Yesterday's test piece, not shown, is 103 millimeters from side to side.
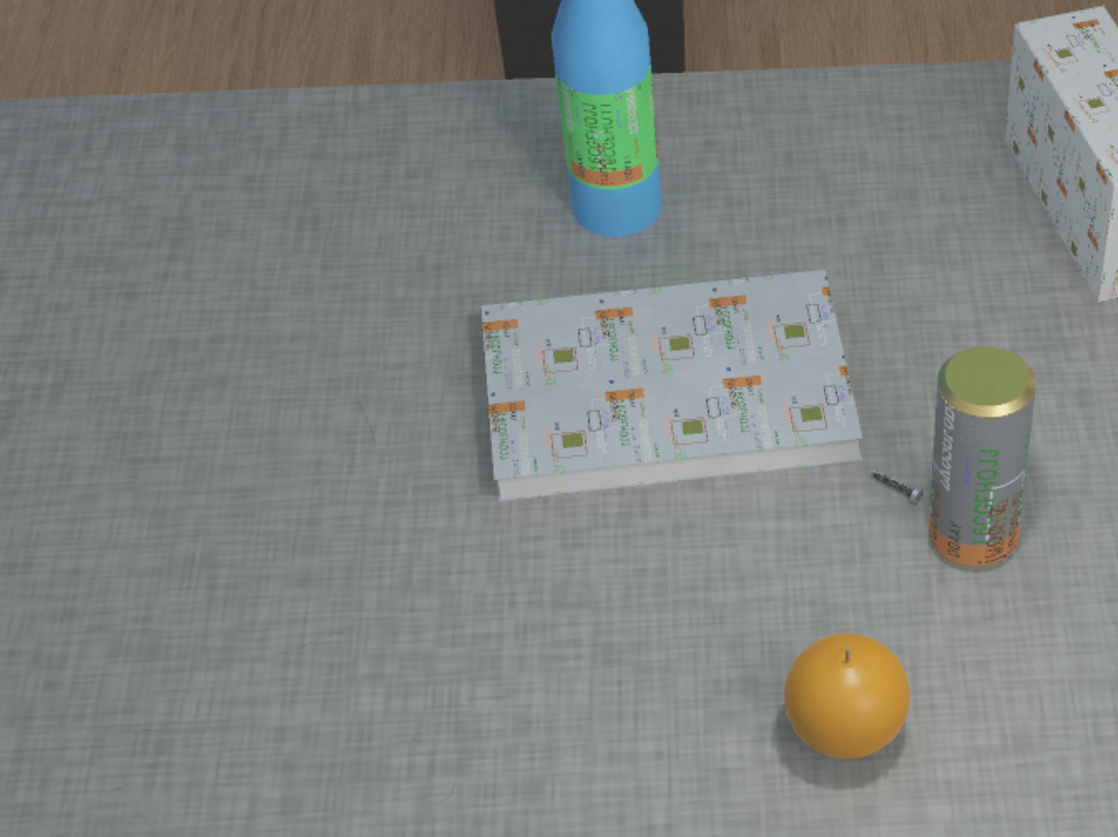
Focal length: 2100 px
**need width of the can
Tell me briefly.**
Edge to edge, the can spans 51 millimeters.

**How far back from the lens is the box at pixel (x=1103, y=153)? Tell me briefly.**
The camera sees the box at pixel (x=1103, y=153) at a depth of 1296 millimeters.

